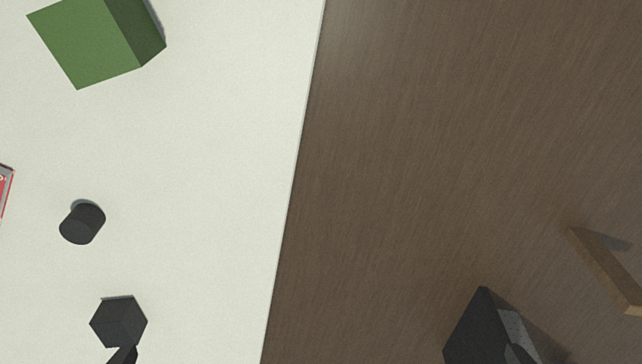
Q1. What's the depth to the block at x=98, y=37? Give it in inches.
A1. 11.2 inches

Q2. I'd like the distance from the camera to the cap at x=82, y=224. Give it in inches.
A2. 16.2 inches

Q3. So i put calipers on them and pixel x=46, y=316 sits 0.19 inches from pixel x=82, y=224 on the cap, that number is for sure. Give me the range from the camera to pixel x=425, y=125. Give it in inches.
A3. 50.8 inches

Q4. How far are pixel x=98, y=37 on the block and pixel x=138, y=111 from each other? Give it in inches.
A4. 3.8 inches

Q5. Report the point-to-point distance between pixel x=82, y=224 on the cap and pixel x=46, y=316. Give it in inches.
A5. Roughly 8.5 inches. The 0.19 inches figure must have the wrong number or unit.

